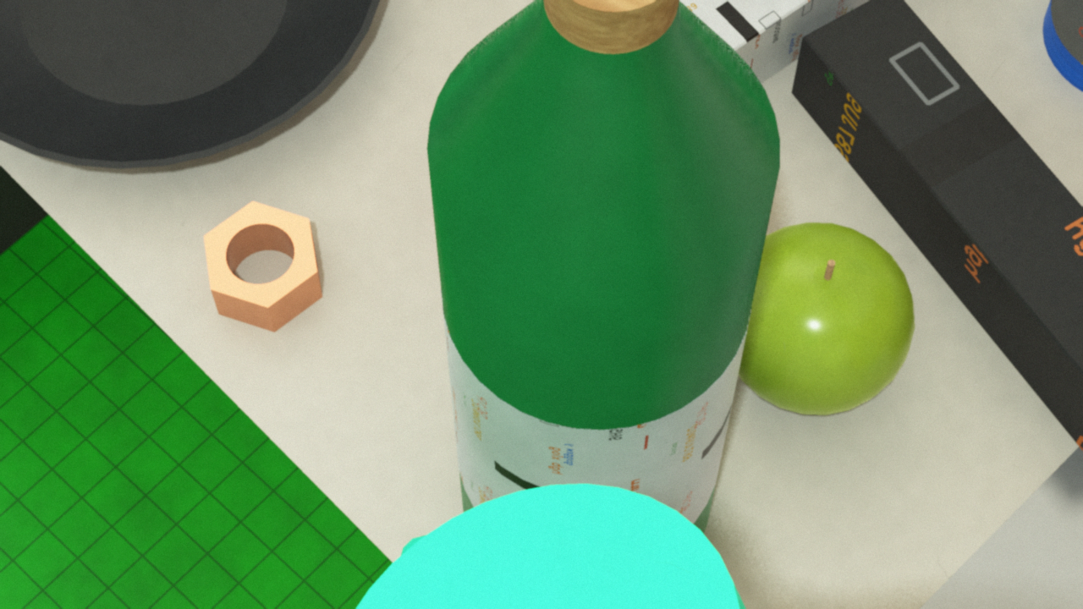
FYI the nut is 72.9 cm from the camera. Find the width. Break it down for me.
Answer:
Depth: about 72.9 cm (your figure)
Endpoints: (209, 275), (316, 258)
Apparent span = sqrt((316 - 209)^2 + (275 - 258)^2) = 108 px
Focal length: about 2030 px
Actual span = depth * apparent span / focal length = 72.9 * 108 / 2030 = 3.9 cm
